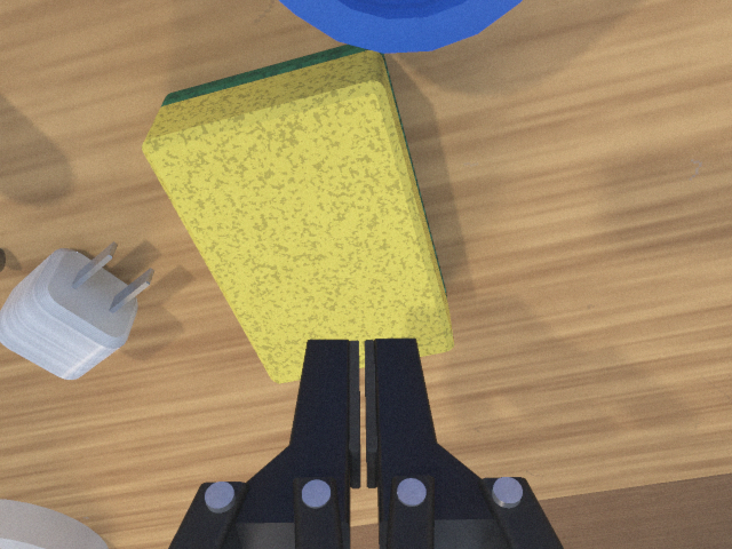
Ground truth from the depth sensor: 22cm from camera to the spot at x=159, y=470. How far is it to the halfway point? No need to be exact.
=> 11cm
